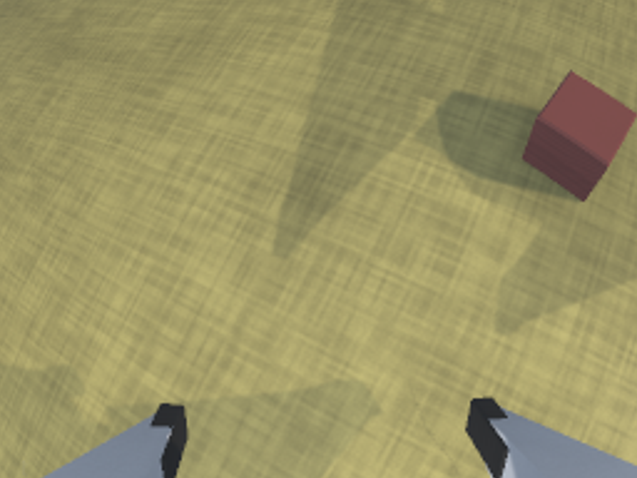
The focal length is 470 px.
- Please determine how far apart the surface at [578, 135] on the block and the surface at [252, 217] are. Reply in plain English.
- Just about 11 cm.
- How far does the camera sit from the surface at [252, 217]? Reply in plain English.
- Around 16.3 cm.
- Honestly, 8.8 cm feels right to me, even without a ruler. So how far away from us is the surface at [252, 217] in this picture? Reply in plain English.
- I'd say 16.3 cm.
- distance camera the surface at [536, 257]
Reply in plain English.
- That's 13.9 cm.
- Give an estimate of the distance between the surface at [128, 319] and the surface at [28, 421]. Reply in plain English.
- Estimated: 6.2 cm.
